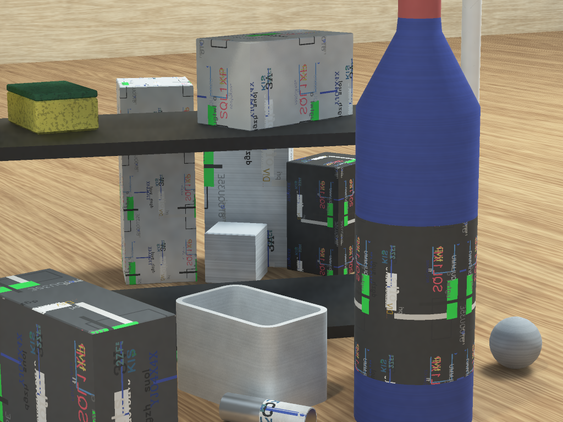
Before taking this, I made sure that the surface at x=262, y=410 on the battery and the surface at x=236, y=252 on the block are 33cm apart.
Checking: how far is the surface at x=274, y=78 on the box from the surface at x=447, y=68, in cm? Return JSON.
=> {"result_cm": 22.6}
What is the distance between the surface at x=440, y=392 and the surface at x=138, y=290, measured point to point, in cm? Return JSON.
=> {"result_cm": 35.7}
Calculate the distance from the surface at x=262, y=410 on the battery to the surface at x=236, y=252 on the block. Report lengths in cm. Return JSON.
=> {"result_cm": 33}
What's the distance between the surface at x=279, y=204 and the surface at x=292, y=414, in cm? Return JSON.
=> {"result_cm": 39.6}
